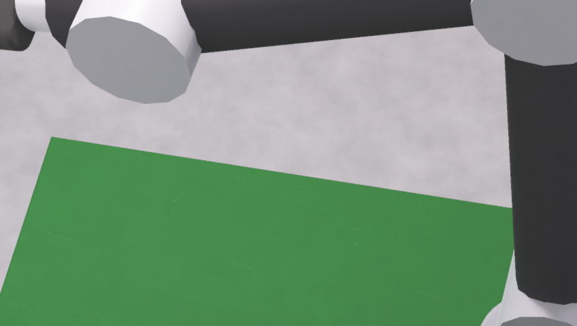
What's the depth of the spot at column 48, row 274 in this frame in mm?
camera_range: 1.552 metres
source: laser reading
1552 mm
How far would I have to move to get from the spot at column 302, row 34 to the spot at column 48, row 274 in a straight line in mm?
526 mm
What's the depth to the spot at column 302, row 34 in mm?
1120 mm
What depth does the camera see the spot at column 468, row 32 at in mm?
2629 mm
